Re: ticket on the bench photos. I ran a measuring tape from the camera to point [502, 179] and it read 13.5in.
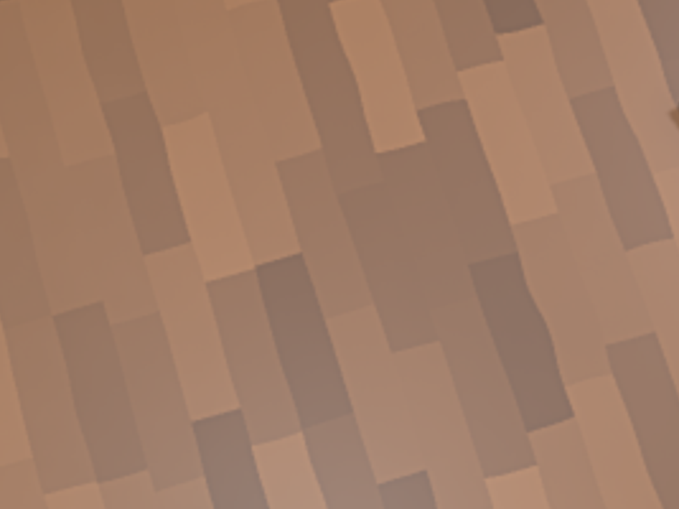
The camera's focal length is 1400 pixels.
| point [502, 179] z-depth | 13.5in |
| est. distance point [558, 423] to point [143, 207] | 4.3in |
